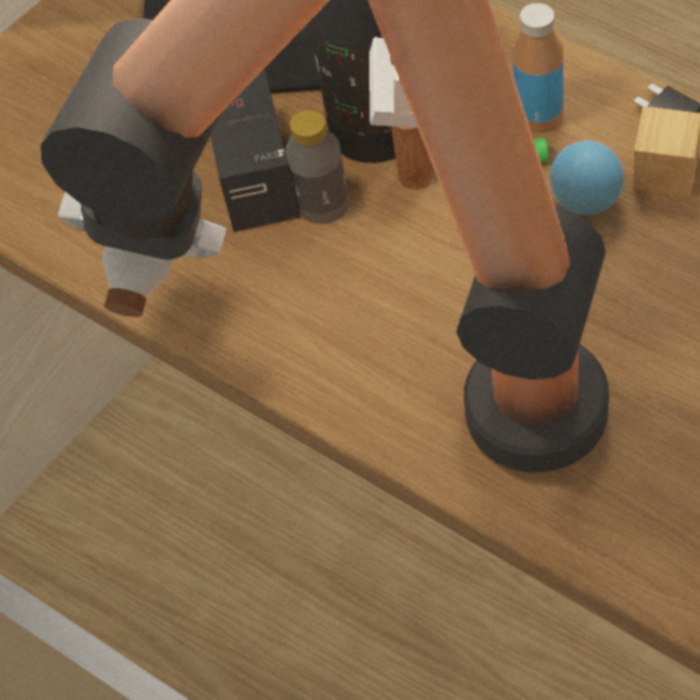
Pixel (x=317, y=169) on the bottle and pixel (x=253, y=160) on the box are 6cm apart.
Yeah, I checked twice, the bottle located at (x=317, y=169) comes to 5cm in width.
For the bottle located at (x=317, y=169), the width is 5cm.
